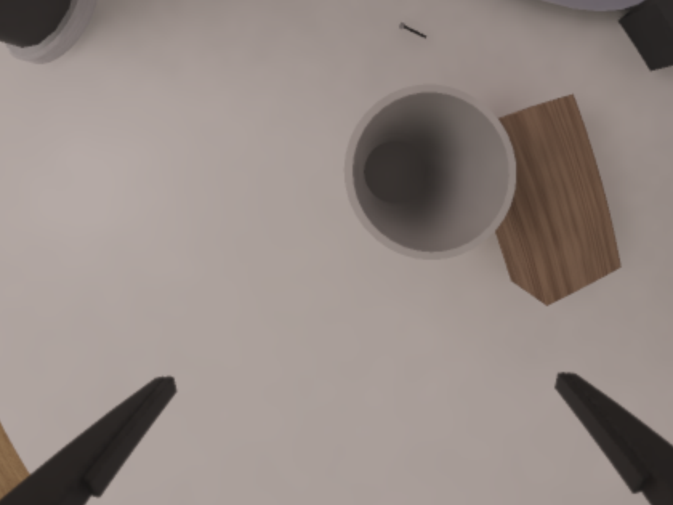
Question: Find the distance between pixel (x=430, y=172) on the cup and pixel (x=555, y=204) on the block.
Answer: ~7.8 cm

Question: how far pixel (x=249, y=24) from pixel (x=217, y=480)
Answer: Approximately 35.8 cm.

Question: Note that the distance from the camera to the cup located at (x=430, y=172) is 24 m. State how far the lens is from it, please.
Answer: 24 m can't be right. It looks like about 24 cm.

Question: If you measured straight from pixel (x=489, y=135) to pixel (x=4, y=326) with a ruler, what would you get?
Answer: They're about 40.7 cm apart.

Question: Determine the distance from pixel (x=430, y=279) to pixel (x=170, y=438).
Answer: Roughly 24.8 cm.

